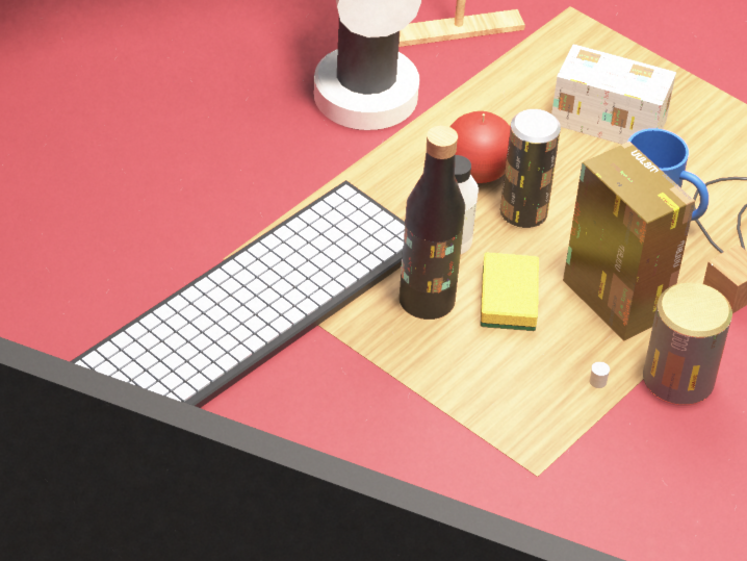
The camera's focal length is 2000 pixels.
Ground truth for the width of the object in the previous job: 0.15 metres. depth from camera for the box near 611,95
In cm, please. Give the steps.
True span ≈ 9.2 cm
Endpoints: (601, 137), (622, 59)
Apparent span = sqrt((622 - 601)^2 + (137 - 59)^2) = 81 px
Distance from the camera = focal length * true span / apparent span = 2000 * 9.2 / 81 = 227.2 cm
